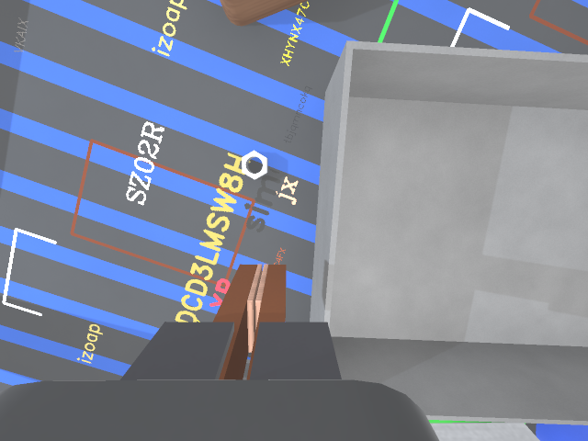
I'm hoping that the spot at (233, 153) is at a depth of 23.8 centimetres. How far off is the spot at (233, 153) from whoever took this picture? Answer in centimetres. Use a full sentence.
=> The distance from the camera to the spot at (233, 153) is 16.6 centimetres.
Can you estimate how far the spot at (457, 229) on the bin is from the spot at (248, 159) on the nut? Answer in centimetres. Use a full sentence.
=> Between the spot at (248, 159) on the nut and the spot at (457, 229) on the bin, the distance is 15.2 centimetres.
